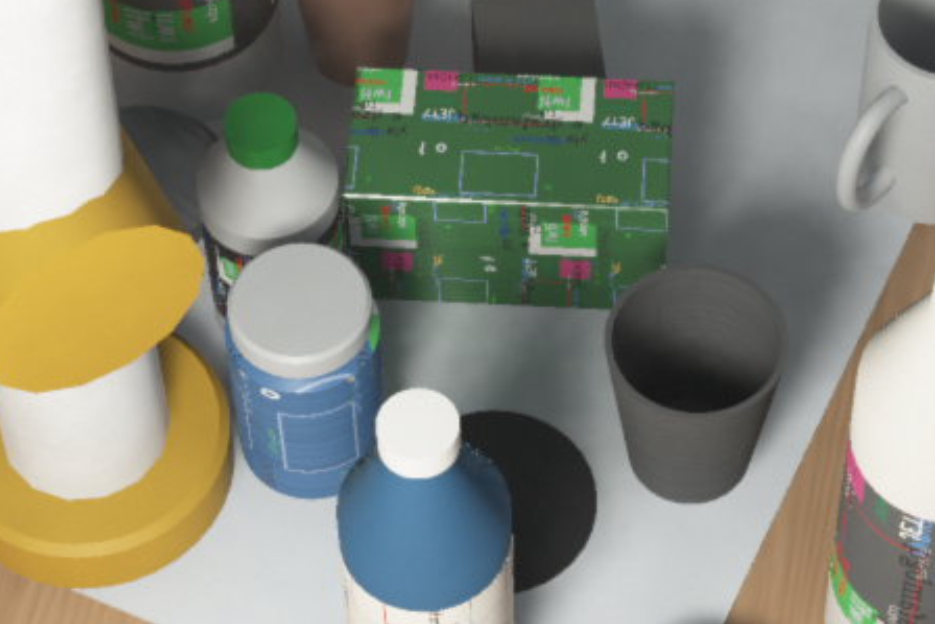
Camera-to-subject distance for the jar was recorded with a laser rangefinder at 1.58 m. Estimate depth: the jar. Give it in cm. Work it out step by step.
Depth: about 158.0 cm, as given
There's nothing to calculate: the depth is 158.0 cm.
